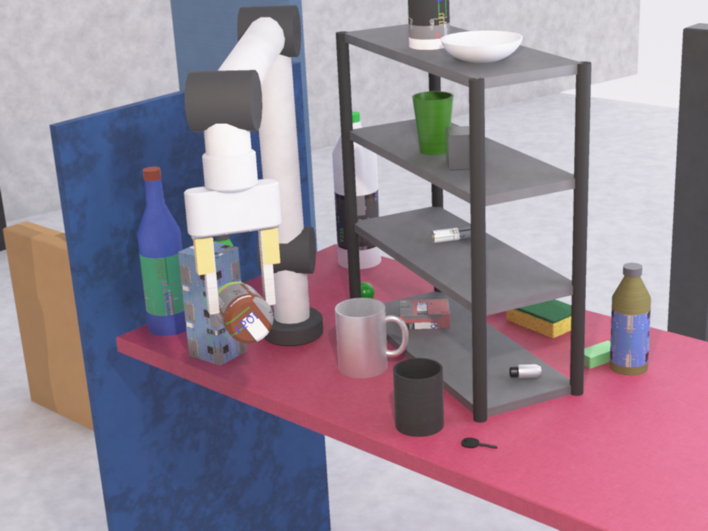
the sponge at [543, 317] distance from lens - 2.03 m
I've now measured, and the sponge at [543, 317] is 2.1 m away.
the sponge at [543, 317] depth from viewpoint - 2.1 m
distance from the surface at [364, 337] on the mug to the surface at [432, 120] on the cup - 0.38 m
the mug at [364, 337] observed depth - 1.96 m
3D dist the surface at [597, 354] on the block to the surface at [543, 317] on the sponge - 0.15 m
